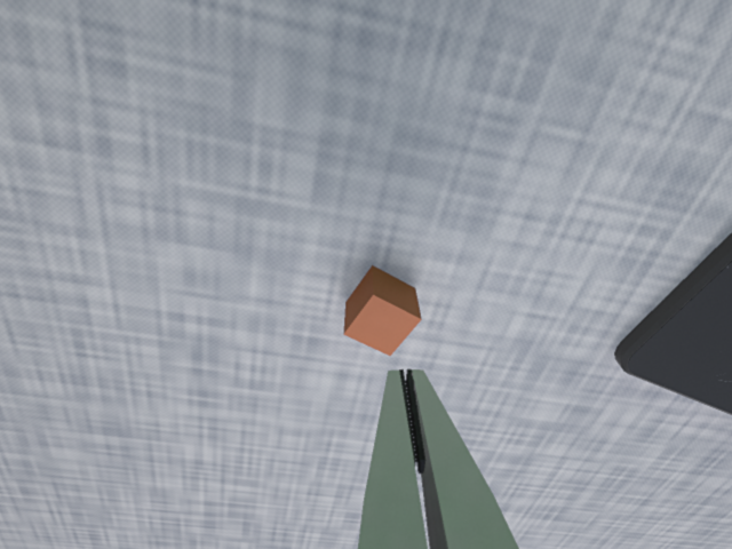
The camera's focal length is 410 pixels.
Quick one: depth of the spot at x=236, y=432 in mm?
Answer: approx. 197 mm
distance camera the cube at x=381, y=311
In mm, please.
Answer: approx. 135 mm
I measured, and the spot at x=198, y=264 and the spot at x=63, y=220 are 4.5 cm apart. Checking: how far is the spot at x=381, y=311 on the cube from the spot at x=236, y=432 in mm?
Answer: approx. 112 mm
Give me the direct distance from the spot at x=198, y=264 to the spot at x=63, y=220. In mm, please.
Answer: 45 mm
